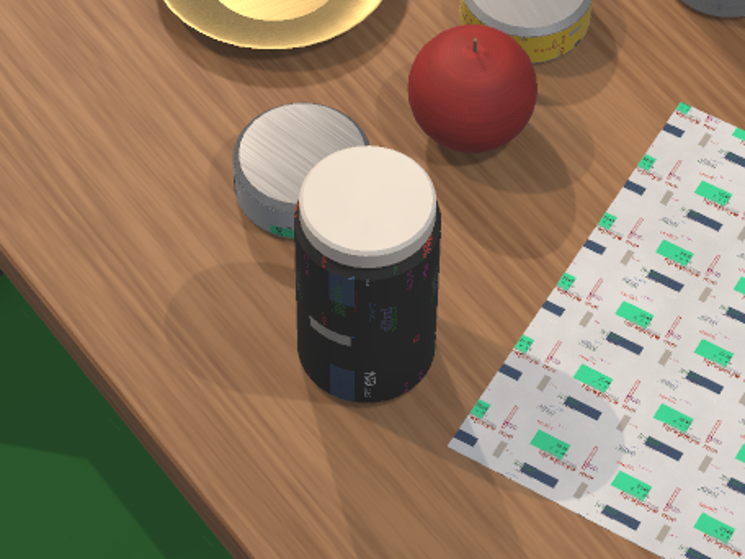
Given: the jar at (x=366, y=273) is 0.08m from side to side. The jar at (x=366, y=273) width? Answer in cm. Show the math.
Actual size ≈ 8.0 cm, as given
Answer: 8.0 cm
